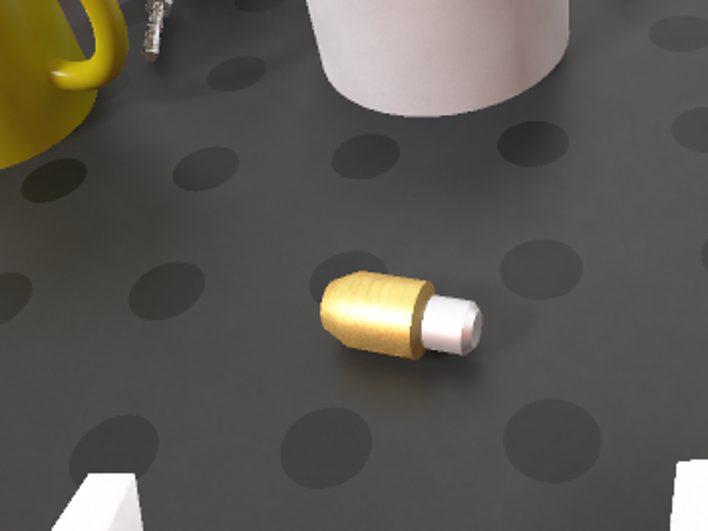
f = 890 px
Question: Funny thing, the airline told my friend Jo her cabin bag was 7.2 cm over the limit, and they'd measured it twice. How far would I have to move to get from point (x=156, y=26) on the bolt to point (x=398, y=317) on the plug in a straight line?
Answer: 19.7 cm

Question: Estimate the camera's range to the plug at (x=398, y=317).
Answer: 21.5 cm

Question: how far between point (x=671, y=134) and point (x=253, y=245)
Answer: 13.2 cm

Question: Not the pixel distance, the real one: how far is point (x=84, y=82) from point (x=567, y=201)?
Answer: 16.7 cm

